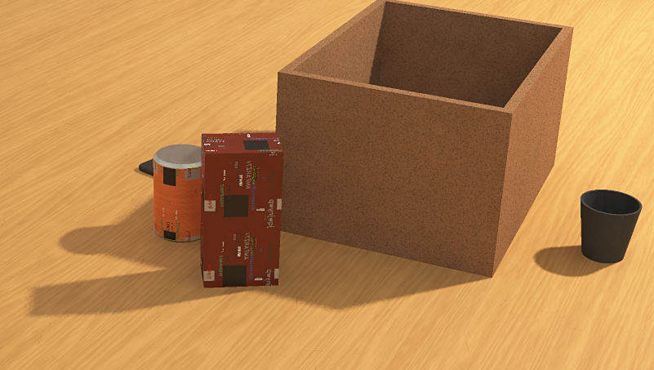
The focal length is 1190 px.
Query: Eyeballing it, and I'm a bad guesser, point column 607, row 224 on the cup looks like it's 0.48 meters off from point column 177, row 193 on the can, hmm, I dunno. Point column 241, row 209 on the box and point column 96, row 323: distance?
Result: My estimate is 0.21 meters.
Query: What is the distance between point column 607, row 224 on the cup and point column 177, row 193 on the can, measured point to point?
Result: That's roughly 0.55 meters.
